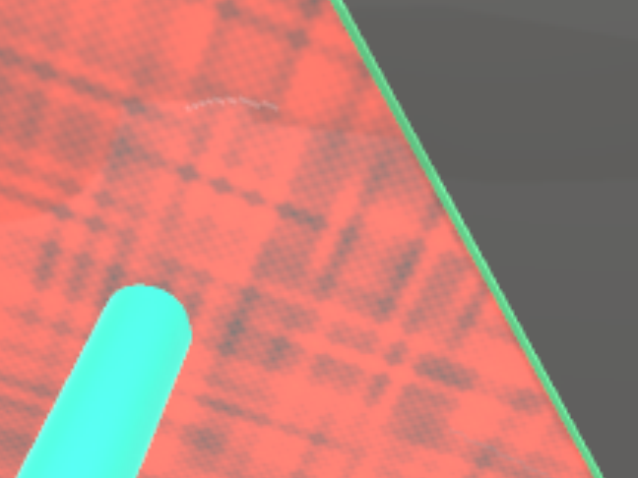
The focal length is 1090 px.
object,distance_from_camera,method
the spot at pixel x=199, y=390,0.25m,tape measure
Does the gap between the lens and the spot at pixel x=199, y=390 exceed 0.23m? yes
